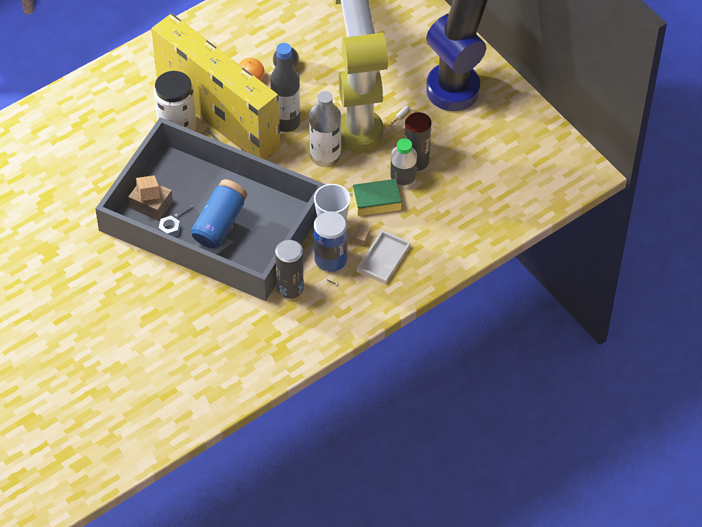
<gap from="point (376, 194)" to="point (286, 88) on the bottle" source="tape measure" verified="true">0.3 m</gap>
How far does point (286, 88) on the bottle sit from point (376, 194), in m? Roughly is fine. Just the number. 0.3
